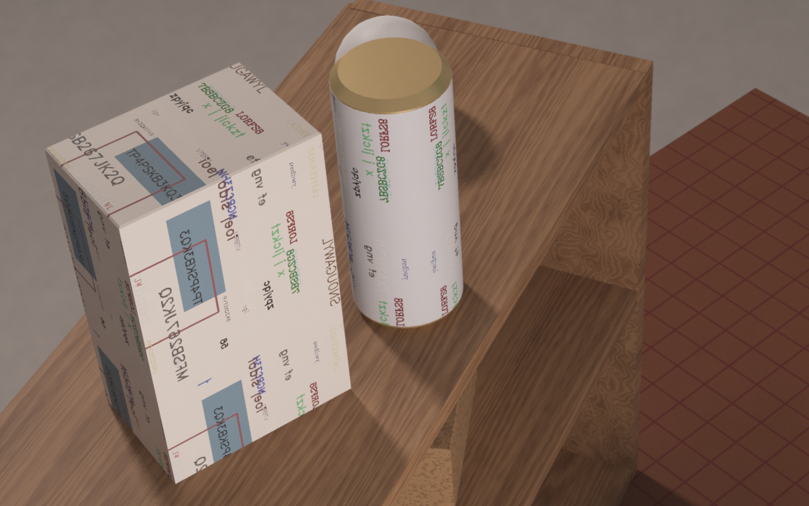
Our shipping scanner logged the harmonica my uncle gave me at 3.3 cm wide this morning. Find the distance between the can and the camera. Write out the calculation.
True size ≈ 5.2 cm
Opposite edges: (341, 185), (457, 179)
Apparent size = sqrt((457 - 341)^2 + (185 - 179)^2) = 116 px
Focal length ≈ 1770 px
Distance = focal length * true size / apparent size = 1770 * 5.2 / 116 = 79.3 cm
